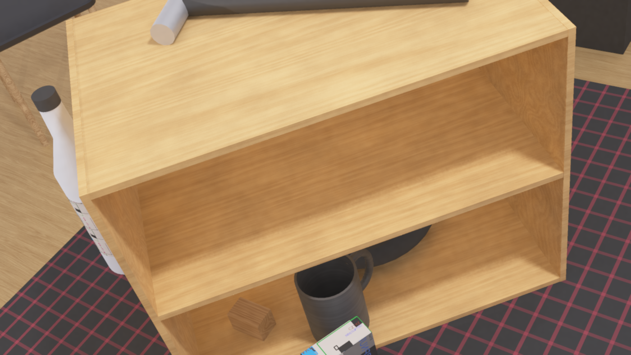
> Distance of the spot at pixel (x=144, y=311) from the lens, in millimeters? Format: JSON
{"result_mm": 1046}
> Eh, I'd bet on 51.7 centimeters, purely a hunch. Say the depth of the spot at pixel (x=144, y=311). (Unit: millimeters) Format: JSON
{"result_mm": 1046}
